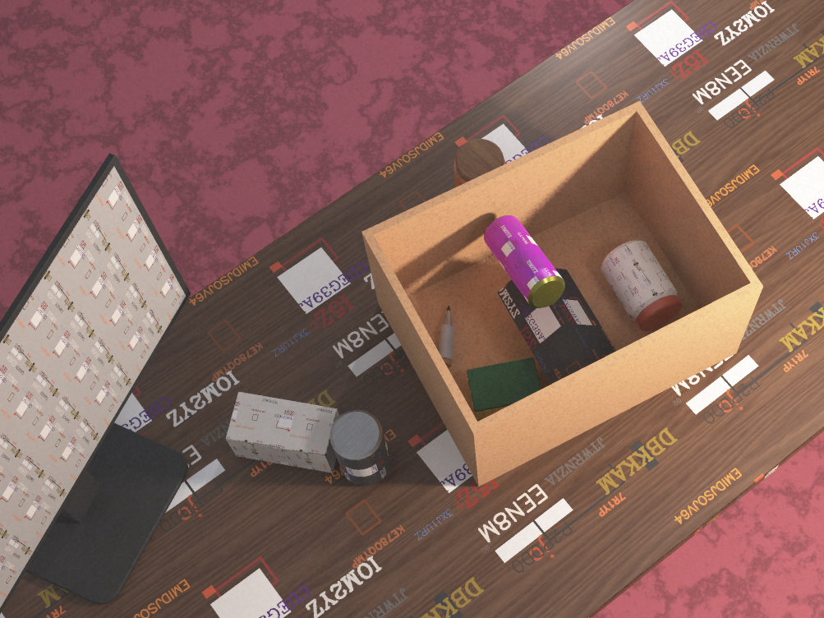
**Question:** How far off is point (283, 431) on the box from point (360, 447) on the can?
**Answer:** Roughly 0.12 meters.

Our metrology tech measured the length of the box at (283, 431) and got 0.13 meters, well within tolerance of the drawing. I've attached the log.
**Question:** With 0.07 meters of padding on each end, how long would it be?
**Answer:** It works out to 0.27 meters.

